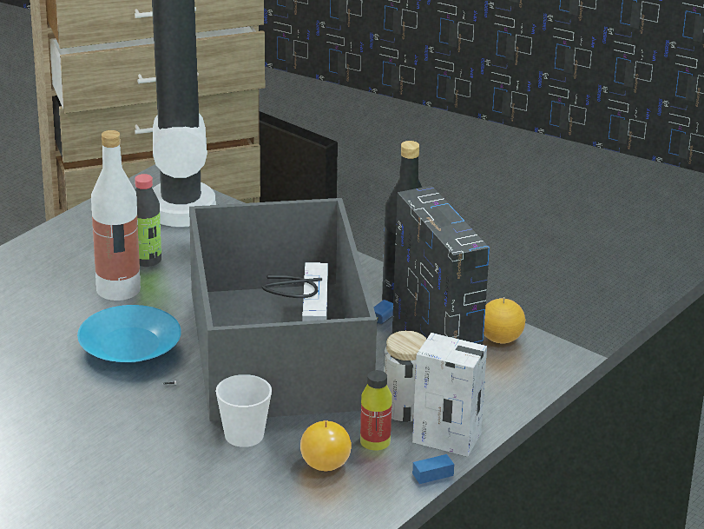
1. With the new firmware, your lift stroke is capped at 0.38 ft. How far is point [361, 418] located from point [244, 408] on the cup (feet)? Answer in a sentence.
My estimate is 0.6 ft.
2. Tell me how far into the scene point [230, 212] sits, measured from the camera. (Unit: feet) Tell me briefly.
Estimated at 10.6 ft.
